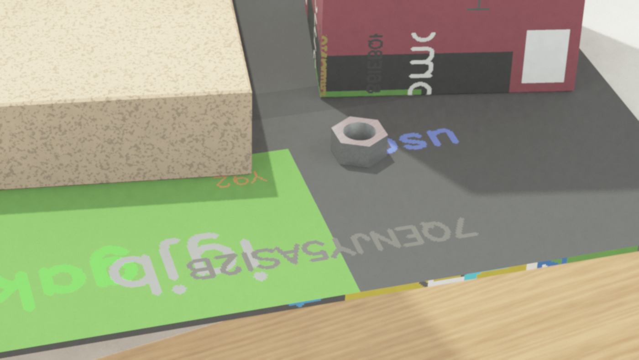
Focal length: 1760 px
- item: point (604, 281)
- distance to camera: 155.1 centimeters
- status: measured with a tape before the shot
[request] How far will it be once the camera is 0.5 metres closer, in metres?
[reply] 1.051 metres.
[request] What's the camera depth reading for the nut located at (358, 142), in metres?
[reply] 0.42 metres.
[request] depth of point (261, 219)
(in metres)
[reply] 0.404 metres.
